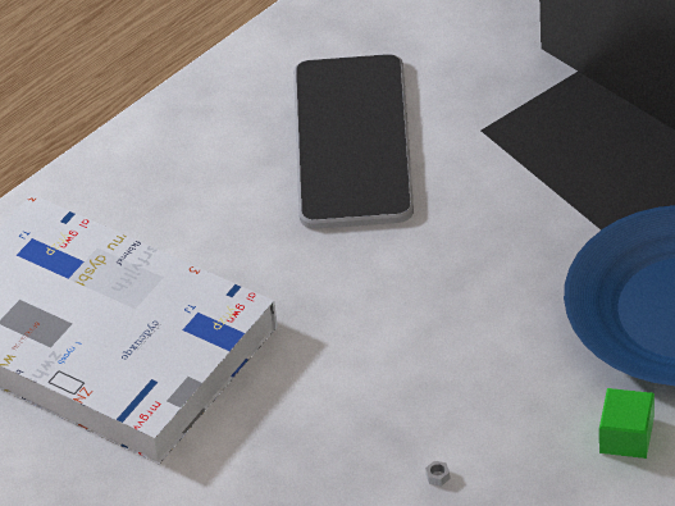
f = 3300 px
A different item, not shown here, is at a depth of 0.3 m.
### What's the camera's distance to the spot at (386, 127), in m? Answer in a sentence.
It's 2.15 m away.

